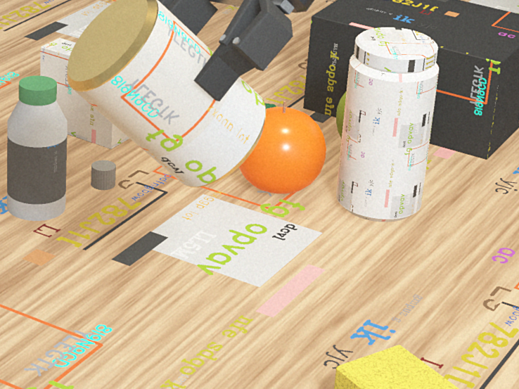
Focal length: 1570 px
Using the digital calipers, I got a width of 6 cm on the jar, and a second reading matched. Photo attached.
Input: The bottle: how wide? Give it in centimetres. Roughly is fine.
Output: 4 cm.
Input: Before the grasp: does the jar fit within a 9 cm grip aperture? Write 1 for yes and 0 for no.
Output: 1
